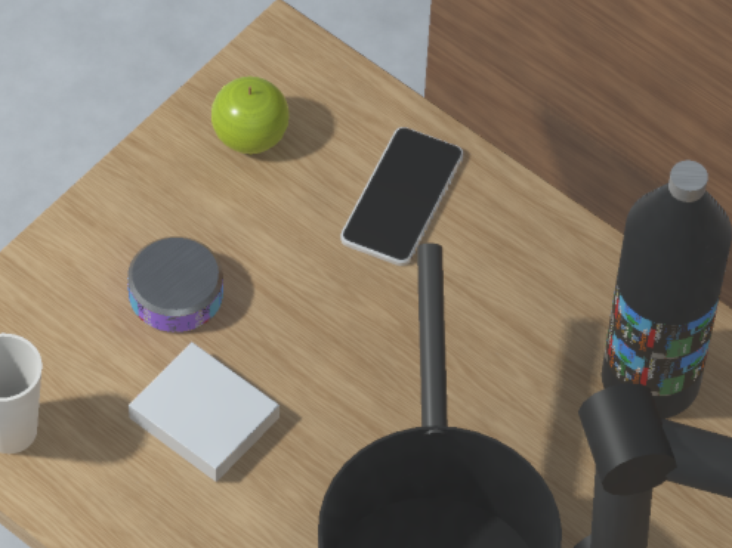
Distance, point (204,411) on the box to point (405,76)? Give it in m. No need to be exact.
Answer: It comes to 1.1 meters.
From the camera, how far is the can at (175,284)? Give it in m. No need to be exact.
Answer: I'd estimate 3 meters.
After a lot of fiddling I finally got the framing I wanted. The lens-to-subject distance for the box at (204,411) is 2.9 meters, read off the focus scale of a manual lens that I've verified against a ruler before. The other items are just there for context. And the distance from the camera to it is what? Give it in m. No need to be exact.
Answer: No need to estimate: it's 2.9 meters.
